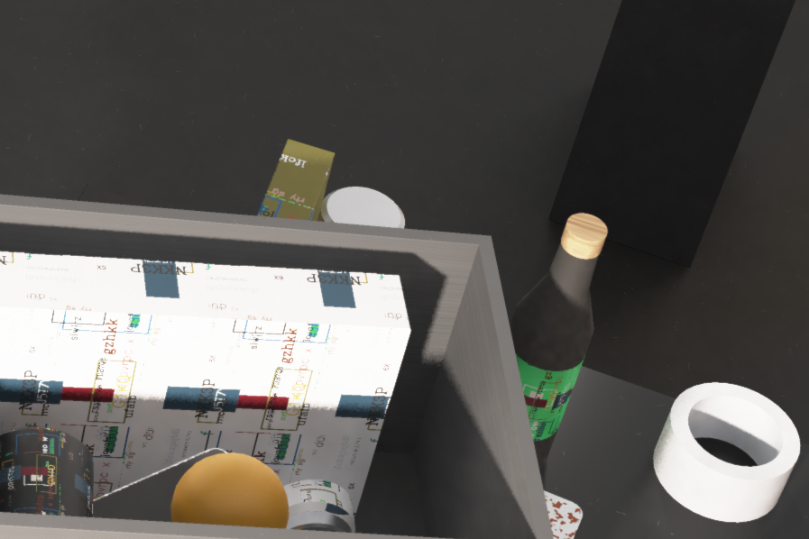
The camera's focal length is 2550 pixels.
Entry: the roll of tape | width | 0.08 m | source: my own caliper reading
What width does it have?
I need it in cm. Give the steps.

True size = 8.0 cm (given)
No estimate is needed, so the answer is 8.0 cm.
